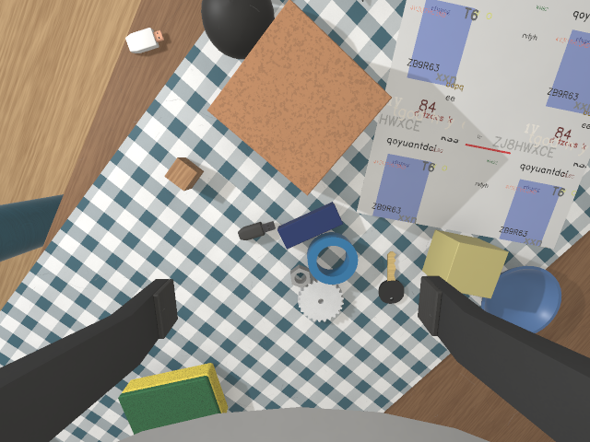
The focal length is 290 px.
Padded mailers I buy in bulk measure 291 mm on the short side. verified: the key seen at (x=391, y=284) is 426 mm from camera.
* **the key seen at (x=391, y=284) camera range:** 426 mm.
